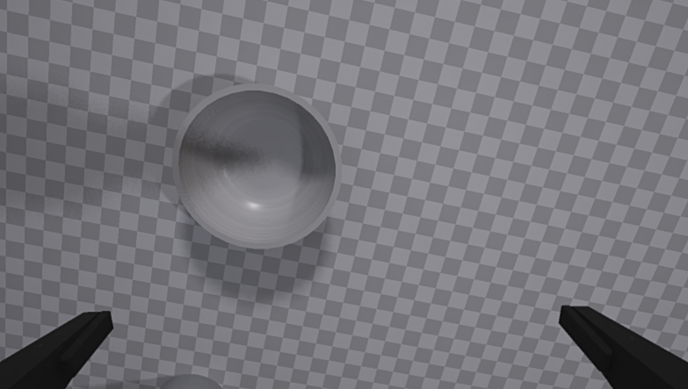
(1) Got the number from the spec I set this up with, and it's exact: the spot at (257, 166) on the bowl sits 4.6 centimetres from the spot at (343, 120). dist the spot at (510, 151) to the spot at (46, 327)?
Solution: about 25.7 centimetres
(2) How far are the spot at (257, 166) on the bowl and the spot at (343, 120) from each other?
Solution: 4.6 centimetres
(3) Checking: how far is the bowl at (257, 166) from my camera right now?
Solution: about 19.8 centimetres
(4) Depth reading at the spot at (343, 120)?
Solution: about 19.7 centimetres
